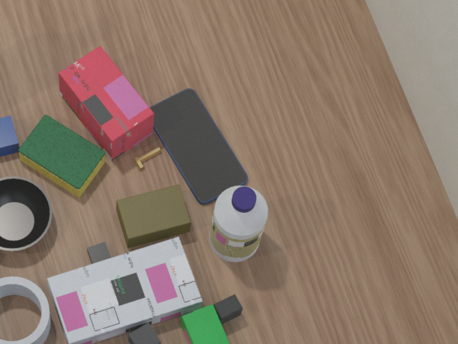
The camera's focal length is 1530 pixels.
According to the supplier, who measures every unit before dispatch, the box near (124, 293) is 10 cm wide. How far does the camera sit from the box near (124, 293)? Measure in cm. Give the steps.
Real size = 10.0 cm (given)
Edge pixels: (113, 257), (136, 329)
Size in the image = sqrt((136 - 113)^2 + (329 - 257)^2) = 76 px
Distance from the camera = focal length * real size / size in the image = 1530 * 10.0 / 76 = 201.3 cm
